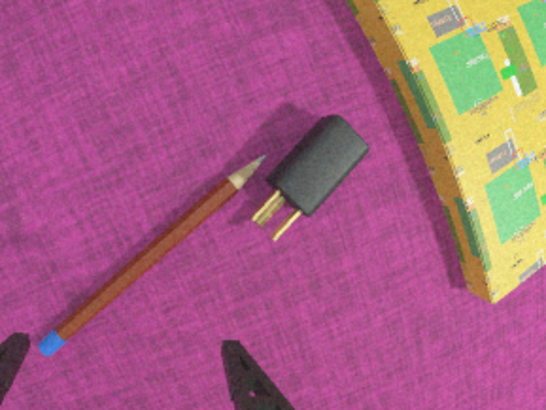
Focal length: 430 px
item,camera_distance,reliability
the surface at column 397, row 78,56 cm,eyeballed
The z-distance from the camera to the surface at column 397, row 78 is 20 cm.
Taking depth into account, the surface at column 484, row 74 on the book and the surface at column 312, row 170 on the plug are 11 cm apart.
